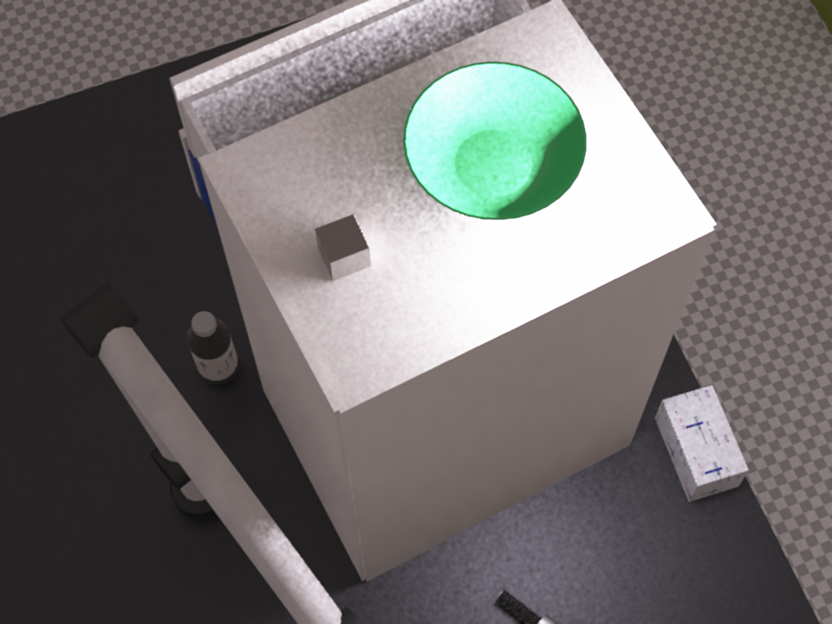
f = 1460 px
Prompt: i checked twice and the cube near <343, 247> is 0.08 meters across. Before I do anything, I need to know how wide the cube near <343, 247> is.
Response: 0.08 meters.

